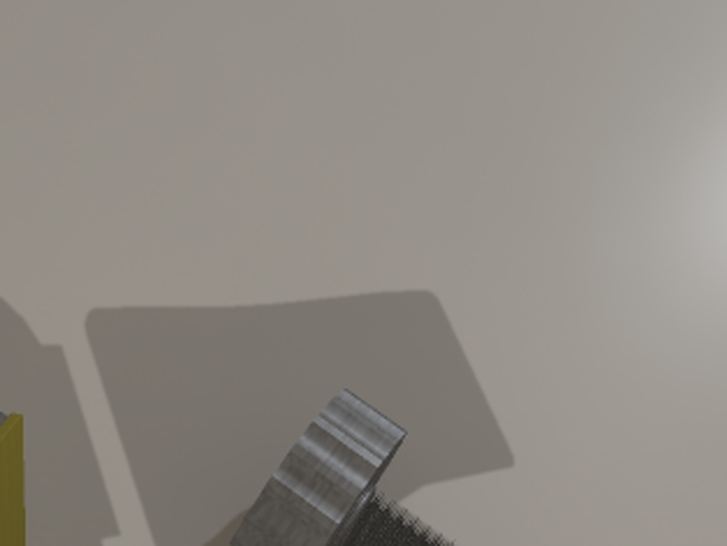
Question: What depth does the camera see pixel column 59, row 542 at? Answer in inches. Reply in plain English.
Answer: The range from the camera to pixel column 59, row 542 is 6.3 in.

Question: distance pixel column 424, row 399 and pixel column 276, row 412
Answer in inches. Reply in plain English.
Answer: The straight-line distance between pixel column 424, row 399 and pixel column 276, row 412 is 1 in.

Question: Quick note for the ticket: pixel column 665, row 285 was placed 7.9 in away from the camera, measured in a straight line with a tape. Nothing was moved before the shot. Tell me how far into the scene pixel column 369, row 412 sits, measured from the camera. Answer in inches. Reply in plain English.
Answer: The scene depth at pixel column 369, row 412 is 5.9 in.

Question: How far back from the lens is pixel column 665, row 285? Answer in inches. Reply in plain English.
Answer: Measured from the camera, pixel column 665, row 285 is 7.9 in away.

